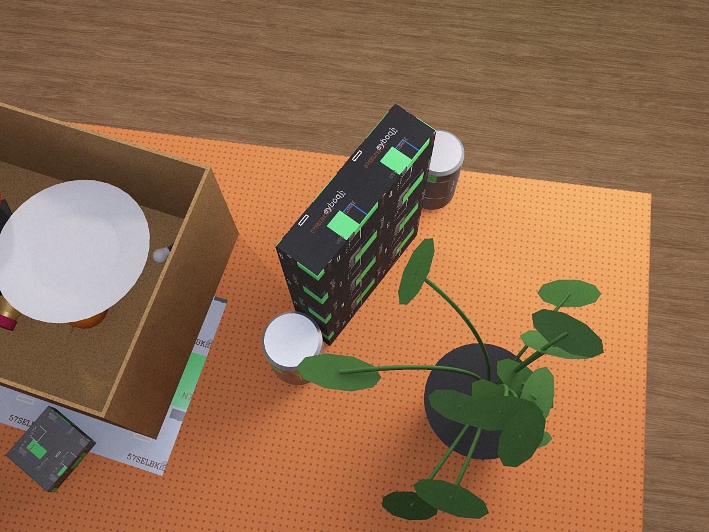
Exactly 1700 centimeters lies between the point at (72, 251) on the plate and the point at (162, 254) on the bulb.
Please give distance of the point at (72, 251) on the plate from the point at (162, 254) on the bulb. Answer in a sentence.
I think there's been a mix-up: it looks like 15.3 centimeters, not 1700 centimeters.
